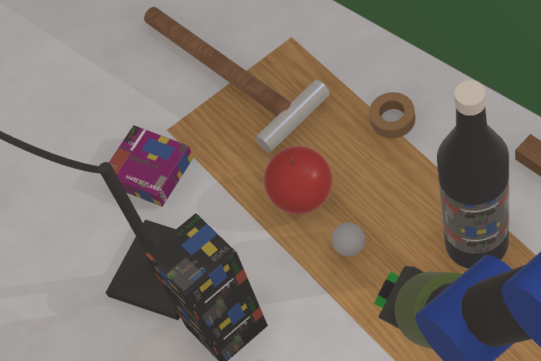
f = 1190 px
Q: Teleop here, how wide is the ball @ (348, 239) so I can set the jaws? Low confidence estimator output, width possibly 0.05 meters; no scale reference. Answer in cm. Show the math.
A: Distance ≈ 139.3 cm
Edge pixels: (331, 239), (364, 239)
Span in the image = 364 − 331 = 33 px
True span = distance × span in the image / focal length = 139.3 × 33 / 1190 = 3.9 cm
